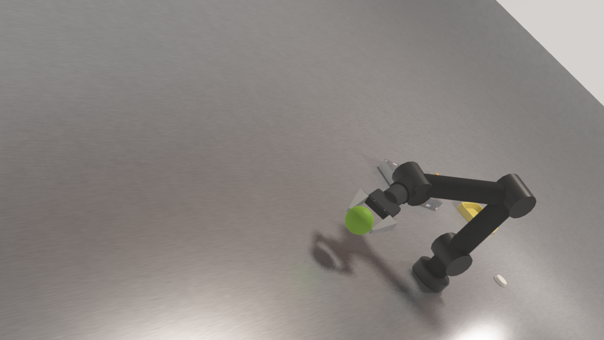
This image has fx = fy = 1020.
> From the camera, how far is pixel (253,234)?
Pixel (253,234) sits about 7.4 feet away.
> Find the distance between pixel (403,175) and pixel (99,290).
About 3.6 feet apart.
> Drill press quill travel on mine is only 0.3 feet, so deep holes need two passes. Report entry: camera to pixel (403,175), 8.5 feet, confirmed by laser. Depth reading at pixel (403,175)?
The camera is 8.5 feet from pixel (403,175).
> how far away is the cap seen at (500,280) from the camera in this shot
That's 10 feet.
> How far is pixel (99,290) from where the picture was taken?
It's 5.6 feet away.
